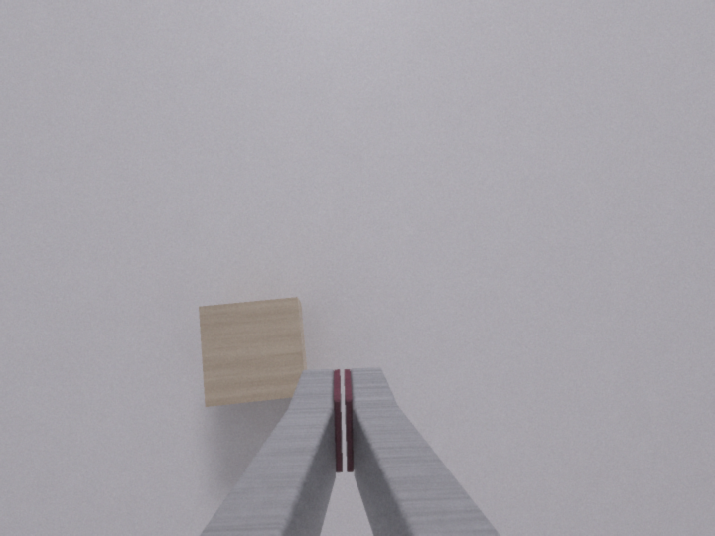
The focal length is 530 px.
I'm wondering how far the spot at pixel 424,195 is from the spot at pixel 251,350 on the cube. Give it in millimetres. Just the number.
108

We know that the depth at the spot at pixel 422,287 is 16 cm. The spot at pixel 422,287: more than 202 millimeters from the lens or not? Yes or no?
No

